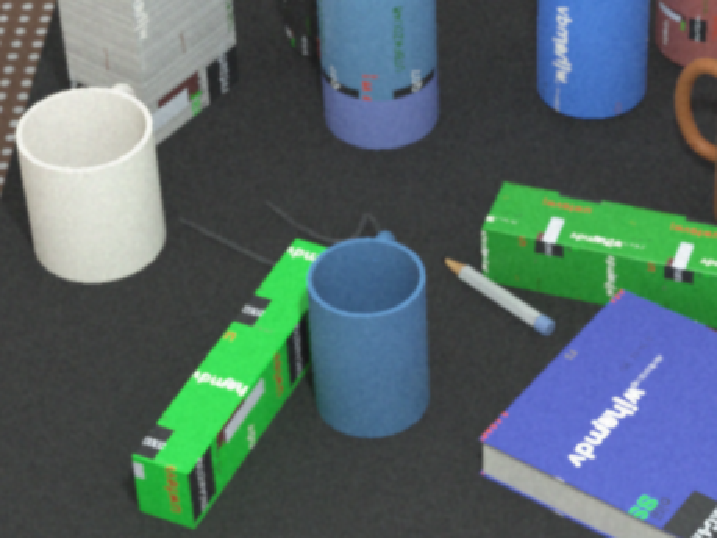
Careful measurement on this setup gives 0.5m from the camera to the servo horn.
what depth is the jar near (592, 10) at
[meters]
Approx. 1.54m.
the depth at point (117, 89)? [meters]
Approx. 1.52m.
